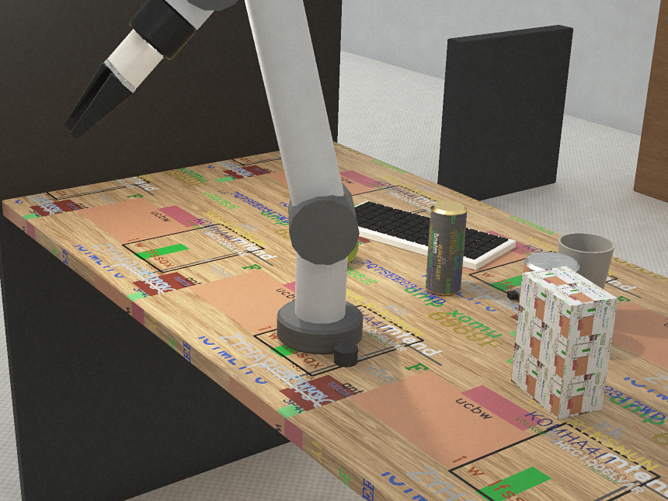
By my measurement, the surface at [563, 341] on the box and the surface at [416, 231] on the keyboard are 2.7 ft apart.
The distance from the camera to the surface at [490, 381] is 6.4 ft.
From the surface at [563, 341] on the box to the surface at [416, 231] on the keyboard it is 2.7 ft.
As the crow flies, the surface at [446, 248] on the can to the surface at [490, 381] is 1.2 ft.
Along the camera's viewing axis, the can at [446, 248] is 7.3 ft out.
